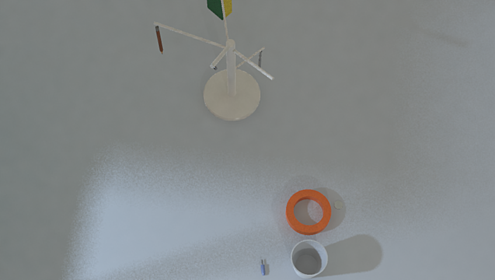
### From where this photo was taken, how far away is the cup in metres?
1.82 meters

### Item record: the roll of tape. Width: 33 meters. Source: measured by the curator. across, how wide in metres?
It looks closer to 0.11 meters, so I'd double-check that 33 meters.

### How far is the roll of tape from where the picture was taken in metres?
1.87 meters

